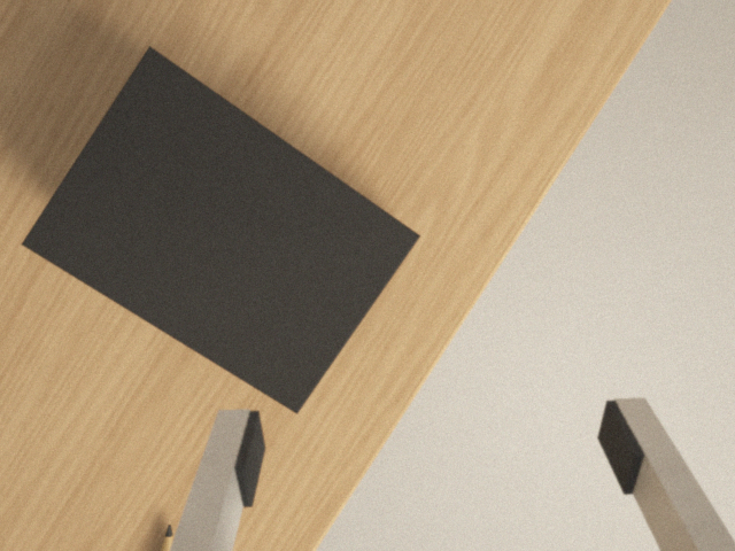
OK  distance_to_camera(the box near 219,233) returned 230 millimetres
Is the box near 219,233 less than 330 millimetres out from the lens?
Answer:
yes
